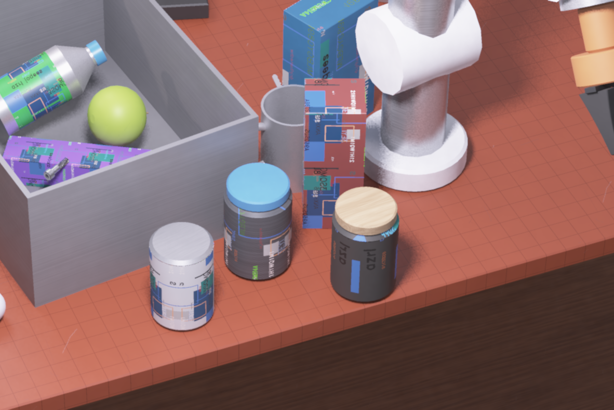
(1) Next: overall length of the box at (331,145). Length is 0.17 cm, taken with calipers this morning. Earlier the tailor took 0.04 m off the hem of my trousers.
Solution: It looks closer to 0.17 m, so I'd double-check that 0.17 cm.
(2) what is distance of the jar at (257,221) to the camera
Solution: ~2.99 m
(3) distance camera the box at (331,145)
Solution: ~3.05 m
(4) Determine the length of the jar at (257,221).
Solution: ~0.14 m
